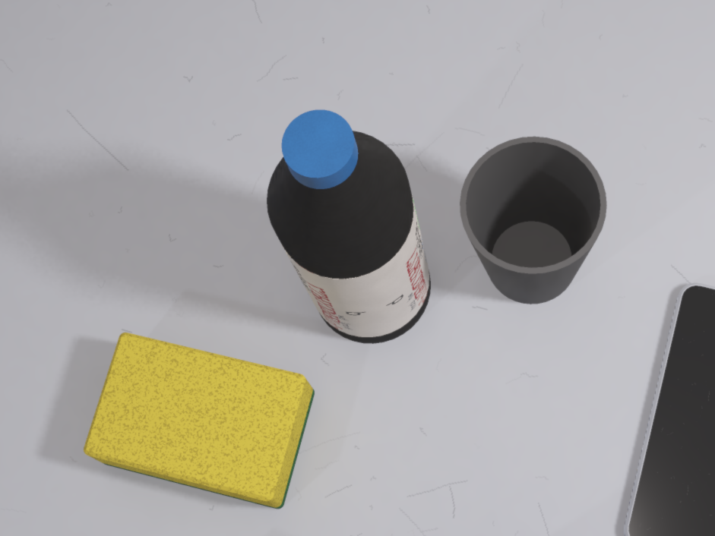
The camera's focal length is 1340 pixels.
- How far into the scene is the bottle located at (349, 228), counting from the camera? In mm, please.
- approximately 579 millimetres
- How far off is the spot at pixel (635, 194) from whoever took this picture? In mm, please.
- approximately 741 millimetres
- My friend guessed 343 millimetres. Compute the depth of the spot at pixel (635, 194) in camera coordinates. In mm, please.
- approximately 741 millimetres
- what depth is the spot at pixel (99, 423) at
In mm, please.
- approximately 701 millimetres
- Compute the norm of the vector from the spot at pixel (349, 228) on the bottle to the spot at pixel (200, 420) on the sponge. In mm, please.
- approximately 169 millimetres
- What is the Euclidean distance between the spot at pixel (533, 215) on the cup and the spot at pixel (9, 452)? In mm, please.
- approximately 316 millimetres
